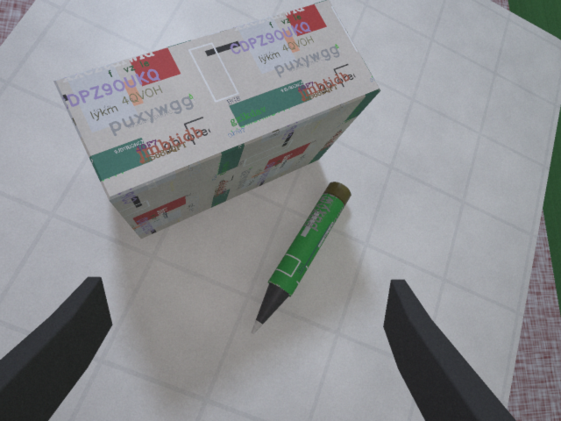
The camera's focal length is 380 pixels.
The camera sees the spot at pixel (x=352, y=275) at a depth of 22.2 centimetres.
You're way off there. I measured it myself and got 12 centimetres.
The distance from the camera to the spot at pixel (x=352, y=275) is 12 centimetres.
